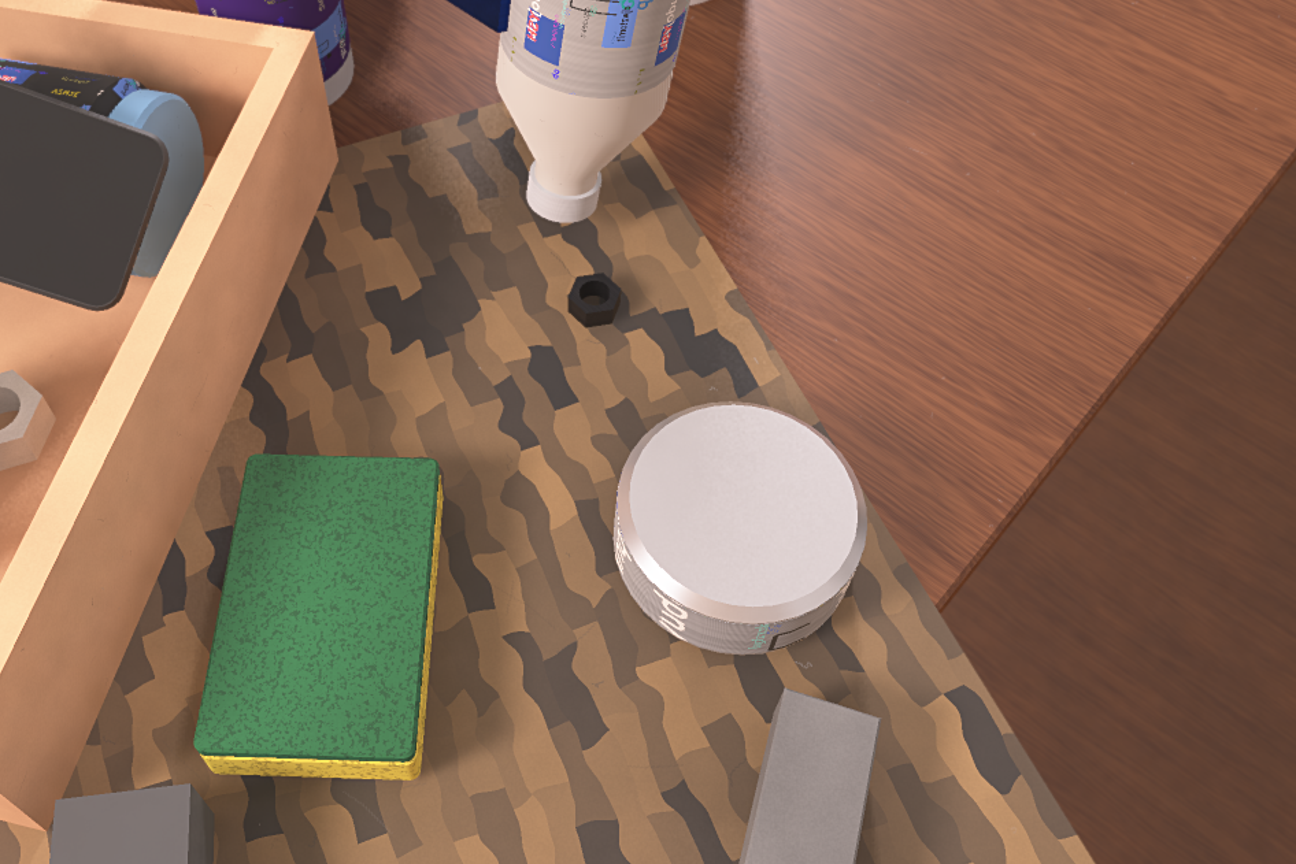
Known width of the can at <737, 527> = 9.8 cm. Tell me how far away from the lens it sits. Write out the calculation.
True size = 9.8 cm (given)
Edge pixels: (622, 473), (850, 581)
Size in pixels = √((850 - 622)² + (581 - 473)²) = 252 px
Focal length ≈ 1250 px
Distance = focal length · true size / size in pixels = 1250 · 9.8 / 252 = 48.6 cm
